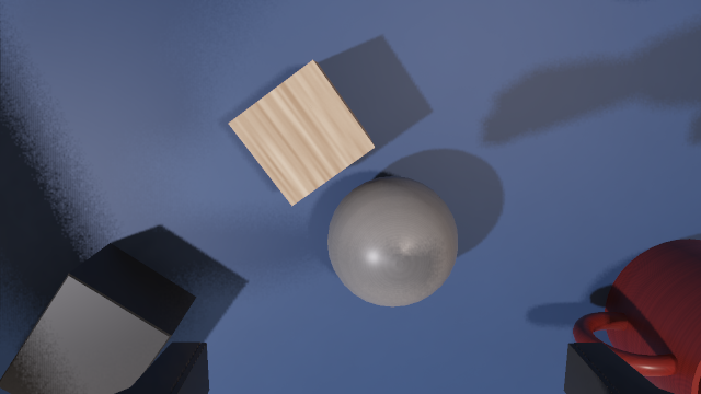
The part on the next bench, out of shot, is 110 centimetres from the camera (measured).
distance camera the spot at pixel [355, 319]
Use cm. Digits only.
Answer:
30.8
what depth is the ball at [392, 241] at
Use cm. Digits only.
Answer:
22.8
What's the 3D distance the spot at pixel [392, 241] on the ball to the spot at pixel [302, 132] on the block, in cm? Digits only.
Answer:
6.4
